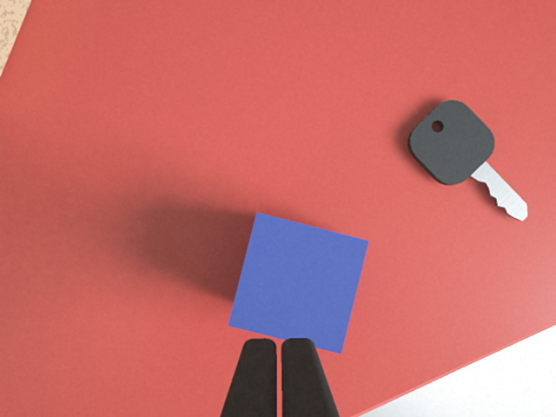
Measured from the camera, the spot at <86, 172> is 14.4 cm away.
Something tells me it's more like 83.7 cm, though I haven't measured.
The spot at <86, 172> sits 14.4 cm from the camera.
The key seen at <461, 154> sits 14.3 cm from the camera.
